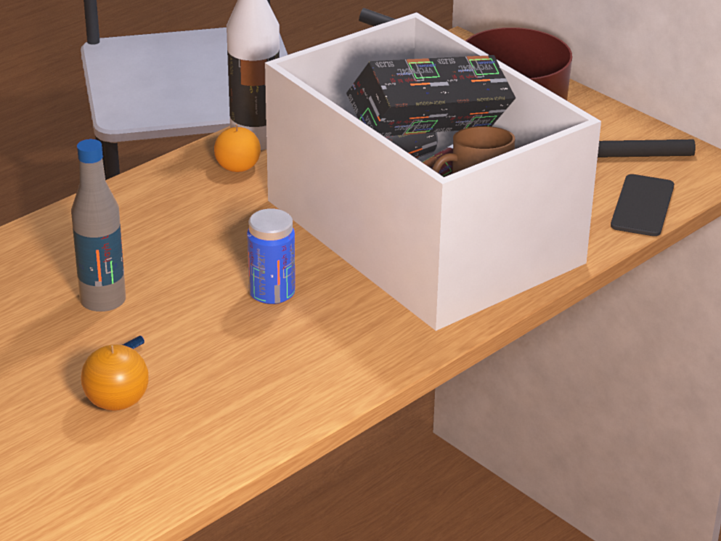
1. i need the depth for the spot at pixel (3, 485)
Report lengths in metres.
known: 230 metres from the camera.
Roughly 1.95 metres. The 230 metres figure must have the wrong number or unit.
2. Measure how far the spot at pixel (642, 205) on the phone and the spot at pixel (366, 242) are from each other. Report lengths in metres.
0.43 metres
